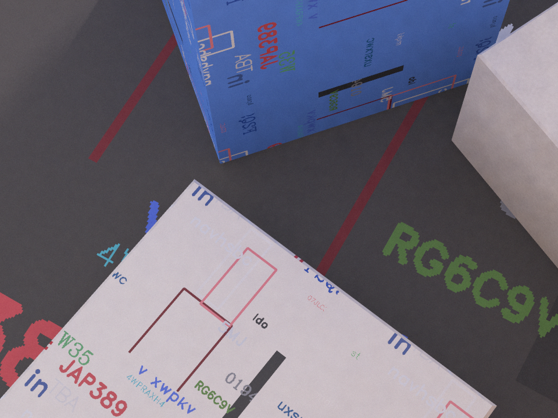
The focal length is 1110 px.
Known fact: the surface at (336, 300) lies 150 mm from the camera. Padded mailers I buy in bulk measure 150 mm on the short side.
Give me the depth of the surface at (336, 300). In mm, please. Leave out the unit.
150

